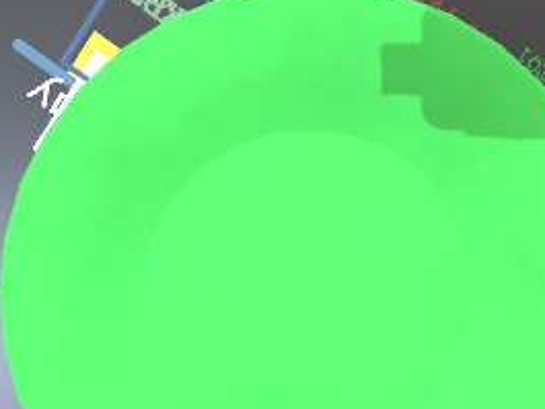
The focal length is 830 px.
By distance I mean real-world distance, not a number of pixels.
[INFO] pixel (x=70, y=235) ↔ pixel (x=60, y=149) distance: 3.1 centimetres.
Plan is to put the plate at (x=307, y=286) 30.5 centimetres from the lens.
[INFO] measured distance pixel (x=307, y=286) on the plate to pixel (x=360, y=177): 4.5 centimetres.
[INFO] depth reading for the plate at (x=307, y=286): 31.4 centimetres.
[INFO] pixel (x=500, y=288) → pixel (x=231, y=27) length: 13.8 centimetres.
